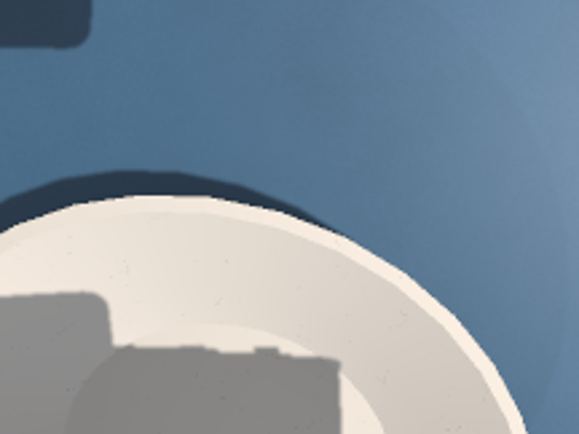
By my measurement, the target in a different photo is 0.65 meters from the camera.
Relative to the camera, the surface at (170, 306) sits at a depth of 0.15 meters.
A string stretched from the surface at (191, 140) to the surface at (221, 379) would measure 0.05 meters.
